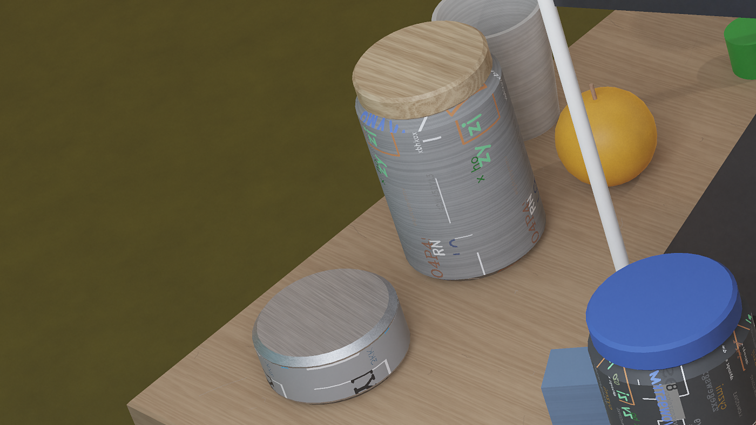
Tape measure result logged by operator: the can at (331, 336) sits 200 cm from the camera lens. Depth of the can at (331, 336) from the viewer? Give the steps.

Distance from the camera ≈ 200.0 cm (your figure)
No estimate is needed, so the answer is 200.0 cm.
